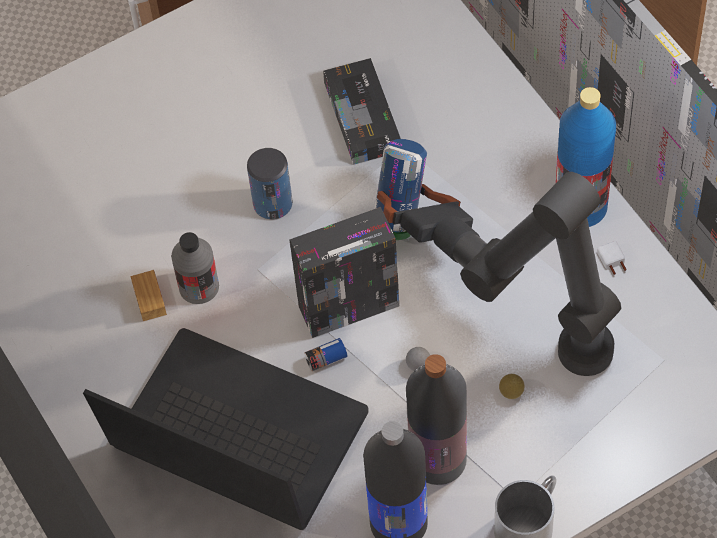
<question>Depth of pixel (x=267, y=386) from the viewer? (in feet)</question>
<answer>Around 11 ft</answer>
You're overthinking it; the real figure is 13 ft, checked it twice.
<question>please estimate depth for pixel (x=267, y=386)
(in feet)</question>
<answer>13 ft</answer>
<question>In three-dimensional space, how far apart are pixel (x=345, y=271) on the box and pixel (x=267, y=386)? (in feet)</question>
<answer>Around 1 ft</answer>
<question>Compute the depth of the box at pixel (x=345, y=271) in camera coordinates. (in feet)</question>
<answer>Around 13 ft</answer>
